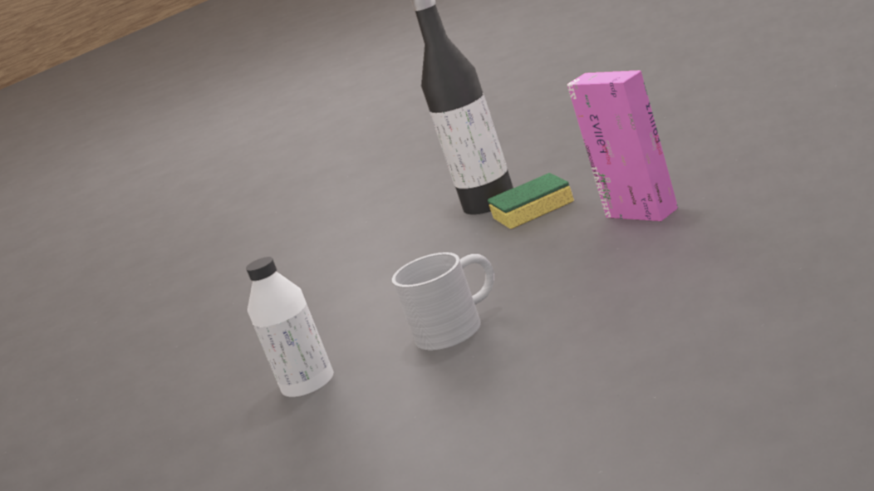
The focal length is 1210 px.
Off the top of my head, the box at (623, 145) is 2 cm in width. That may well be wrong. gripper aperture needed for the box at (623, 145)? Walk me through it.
Depth ≈ 142.6 cm
Edge pixels: (588, 156), (659, 137)
Size in the image = √((659 − 588)² + (156 − 137)²) = 73 px
Real size = depth × size in the image ÷ focal length = 142.6 × 73 ÷ 1210 = 8.6 cm
